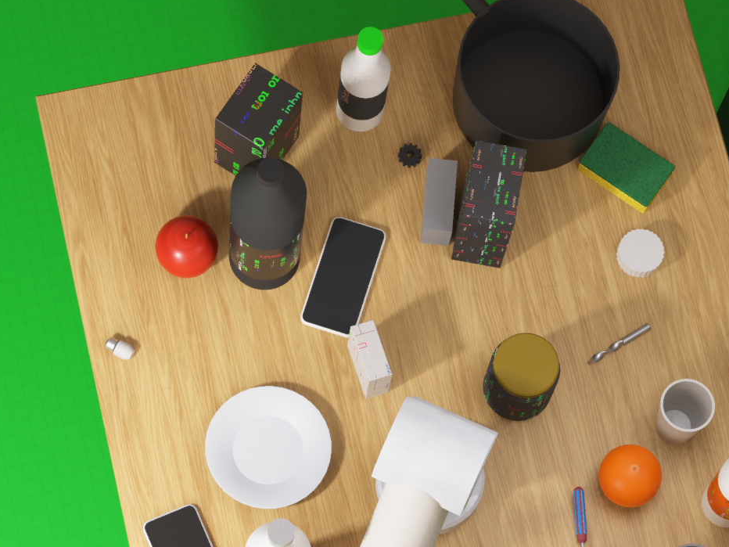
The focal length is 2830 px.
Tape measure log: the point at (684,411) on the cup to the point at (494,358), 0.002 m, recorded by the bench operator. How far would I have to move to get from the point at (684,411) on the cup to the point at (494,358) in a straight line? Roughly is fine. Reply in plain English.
0.002 m can't be right. It looks like about 0.3 m.
